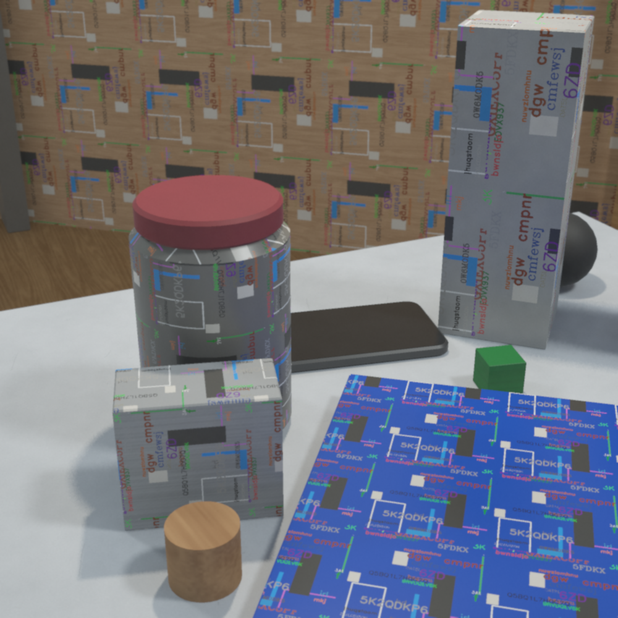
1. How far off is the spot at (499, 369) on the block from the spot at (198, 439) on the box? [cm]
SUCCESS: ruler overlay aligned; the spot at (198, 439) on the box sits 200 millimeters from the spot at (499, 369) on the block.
Straight line: 20 centimeters.
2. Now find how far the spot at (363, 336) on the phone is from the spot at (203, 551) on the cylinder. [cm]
Straight line: 24.6 centimeters.
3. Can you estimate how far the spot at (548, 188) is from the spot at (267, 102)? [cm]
Straight line: 253.5 centimeters.
